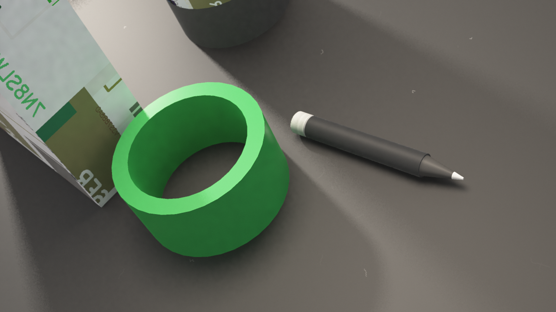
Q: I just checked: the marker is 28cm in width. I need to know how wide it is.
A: That 28cm doesn't fit this picture. I'd estimate 1.4cm.
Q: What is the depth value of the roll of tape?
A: 51.6cm
